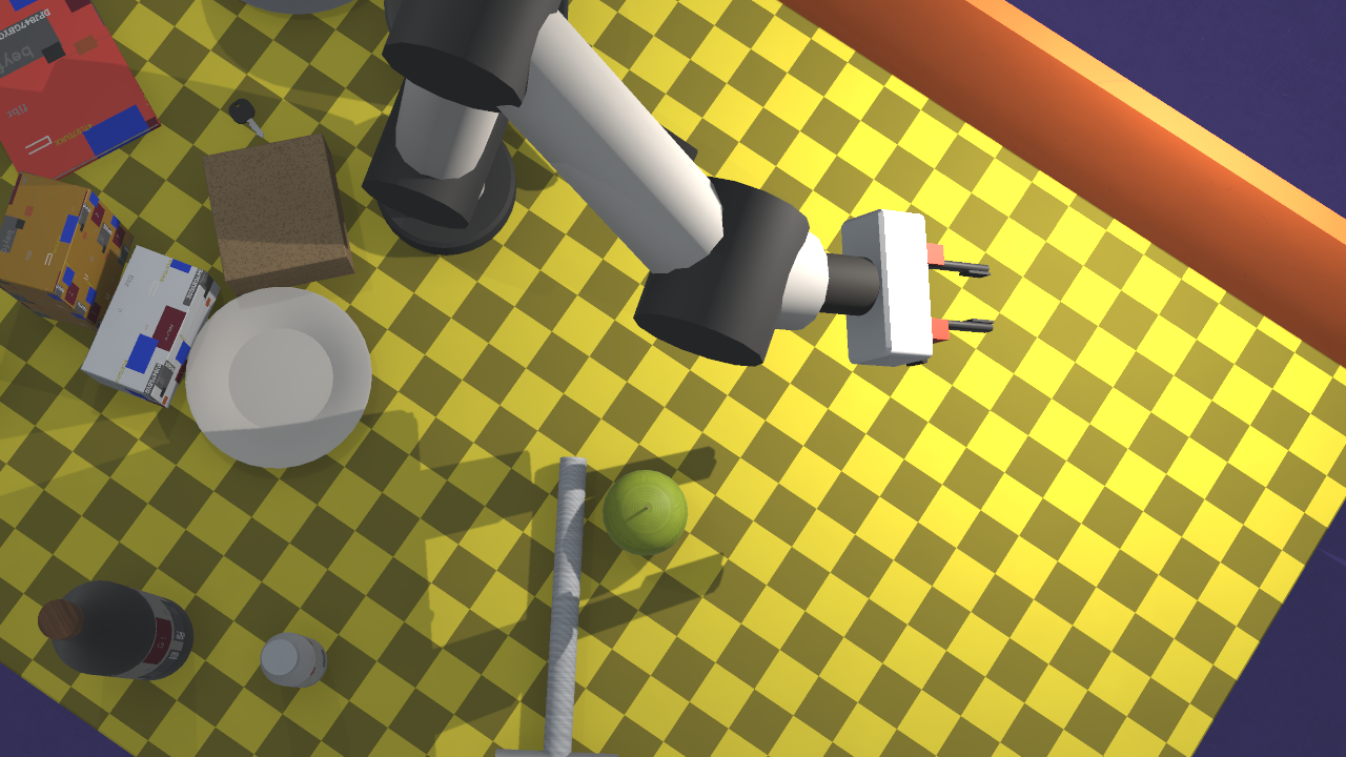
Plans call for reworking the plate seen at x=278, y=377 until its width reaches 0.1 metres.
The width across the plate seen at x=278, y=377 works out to 0.17 metres.
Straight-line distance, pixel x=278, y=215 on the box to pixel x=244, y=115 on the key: 0.14 metres.
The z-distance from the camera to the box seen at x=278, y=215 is 1.68 metres.
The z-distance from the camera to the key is 1.76 metres.
